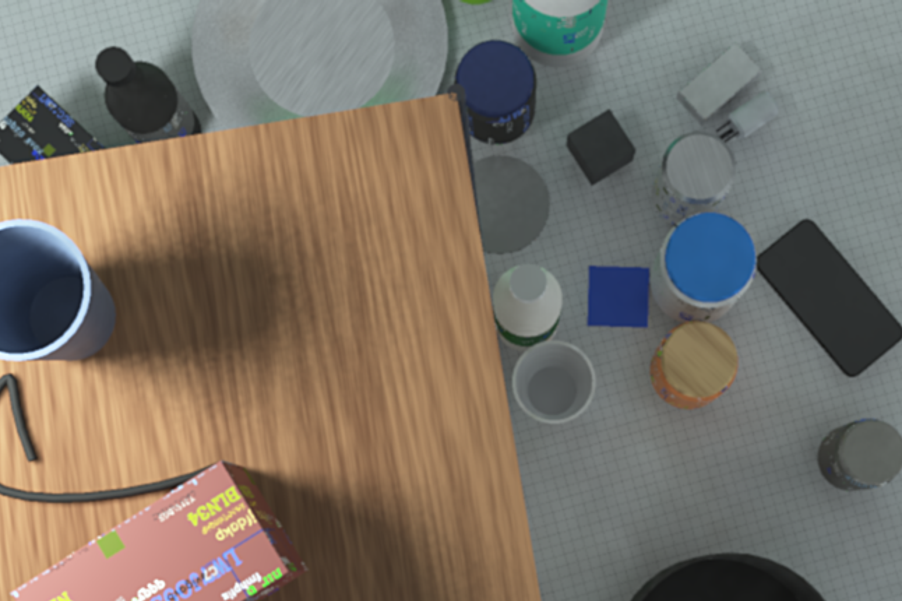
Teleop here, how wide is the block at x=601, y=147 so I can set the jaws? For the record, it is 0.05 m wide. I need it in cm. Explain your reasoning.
Physical span = 5.0 cm (from the question)
Answer: 5.0 cm
